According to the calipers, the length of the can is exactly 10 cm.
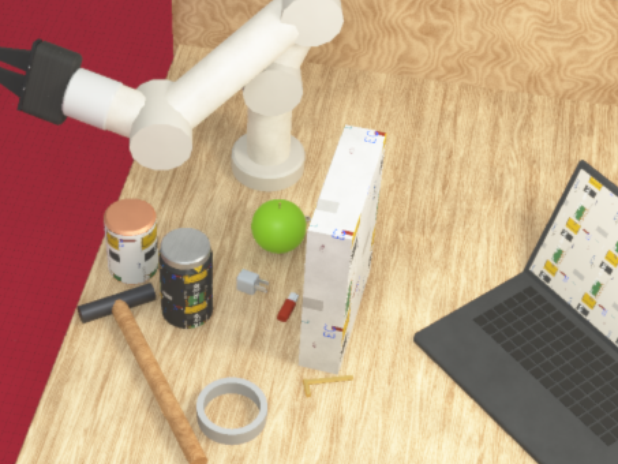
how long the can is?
10 cm
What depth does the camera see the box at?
135 cm
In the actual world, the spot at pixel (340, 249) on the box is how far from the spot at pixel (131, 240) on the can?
28 cm
